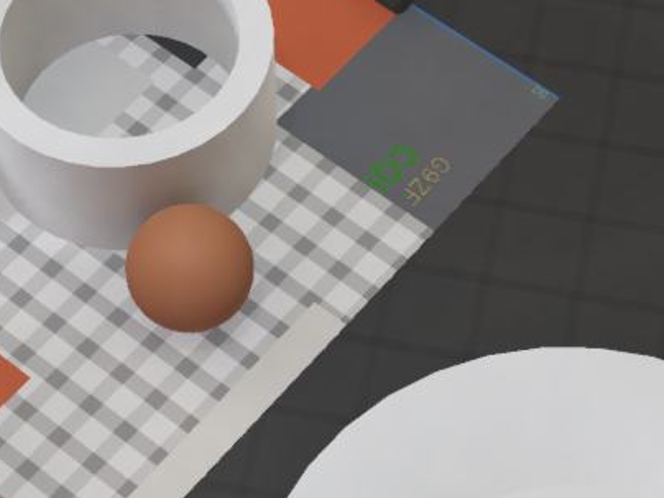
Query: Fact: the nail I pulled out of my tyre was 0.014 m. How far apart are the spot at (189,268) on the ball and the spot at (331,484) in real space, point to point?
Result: approximately 0.077 m
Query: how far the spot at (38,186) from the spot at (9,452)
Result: approximately 0.084 m
